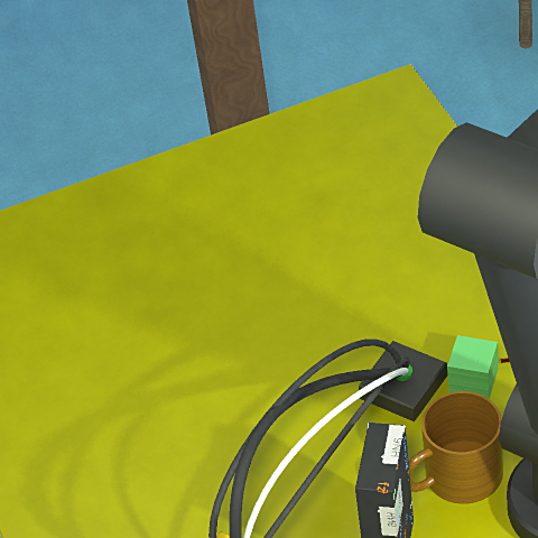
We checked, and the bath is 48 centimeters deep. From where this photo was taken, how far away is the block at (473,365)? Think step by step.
Physical size ≈ 5.7 cm
Edges: (448, 362), (496, 371)
Apparent size = √((496 − 448)² + (371 − 362)²) = 49 px
Focal length ≈ 1910 px
Distance from the camera = focal length × physical size ÷ apparent size = 1910 × 5.7 ÷ 49 = 222.2 cm
